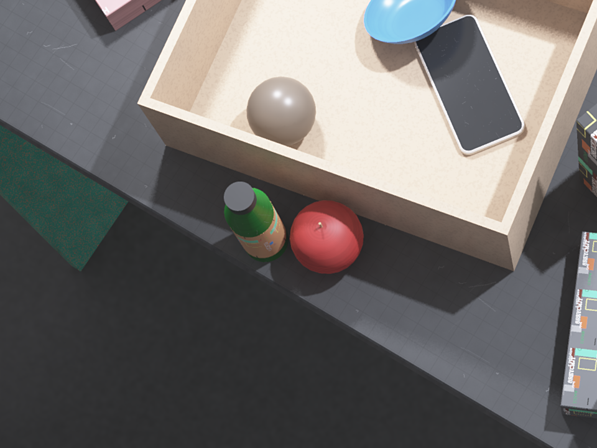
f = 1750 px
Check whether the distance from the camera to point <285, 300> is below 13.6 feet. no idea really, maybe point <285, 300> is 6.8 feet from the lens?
Yep.
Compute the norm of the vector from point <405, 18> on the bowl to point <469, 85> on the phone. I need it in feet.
0.3
